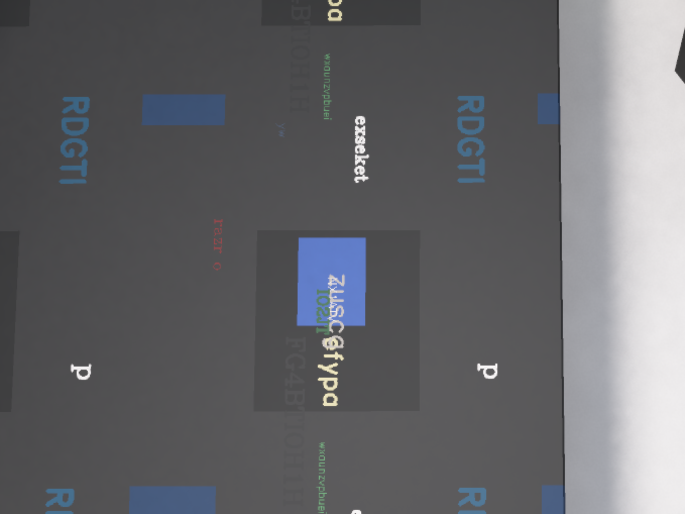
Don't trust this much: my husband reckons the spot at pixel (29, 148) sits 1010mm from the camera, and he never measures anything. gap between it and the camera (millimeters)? 1009mm or so.
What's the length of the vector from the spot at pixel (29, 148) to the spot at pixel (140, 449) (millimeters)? About 126mm.
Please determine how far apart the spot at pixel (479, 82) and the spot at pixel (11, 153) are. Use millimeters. That's roughly 182mm.
